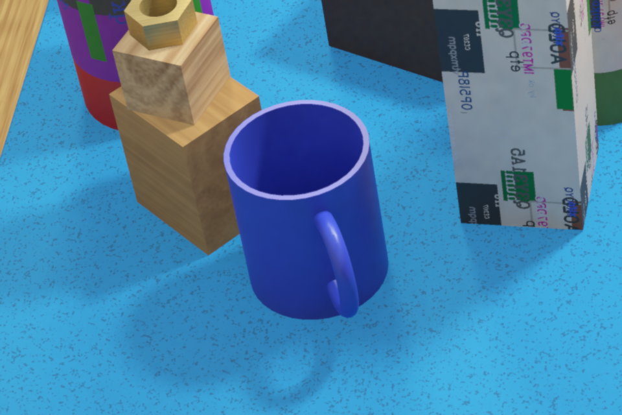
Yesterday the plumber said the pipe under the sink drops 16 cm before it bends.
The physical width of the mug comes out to 7.5 cm.
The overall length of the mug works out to 11.8 cm.
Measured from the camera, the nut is 119.2 cm away.
